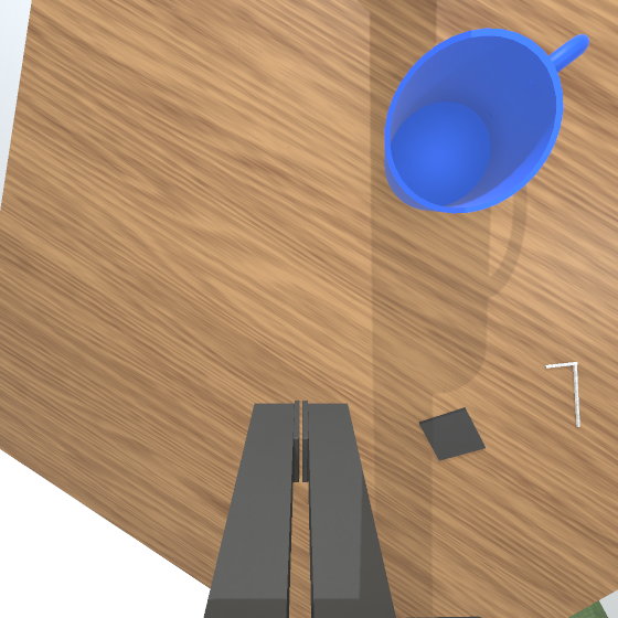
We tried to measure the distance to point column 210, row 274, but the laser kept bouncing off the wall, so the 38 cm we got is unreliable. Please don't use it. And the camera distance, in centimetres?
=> 35.5 cm
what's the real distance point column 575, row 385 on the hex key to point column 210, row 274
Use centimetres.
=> 38.1 cm
